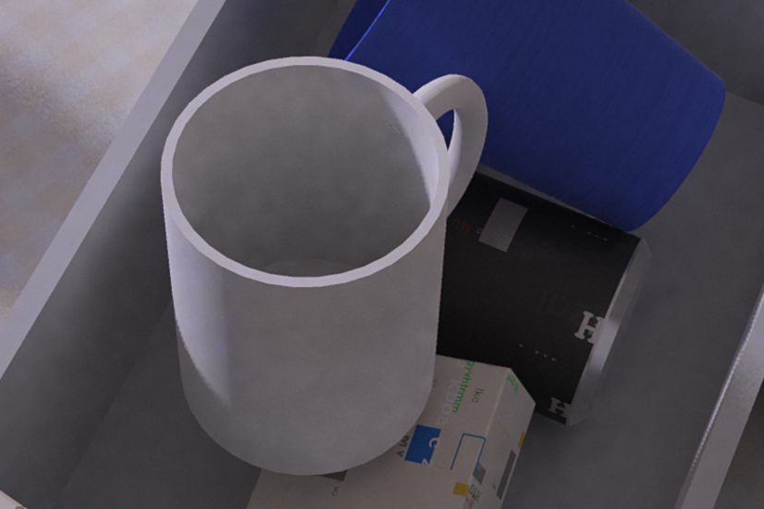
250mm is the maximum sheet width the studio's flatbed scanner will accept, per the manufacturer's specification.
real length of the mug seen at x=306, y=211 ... 125mm
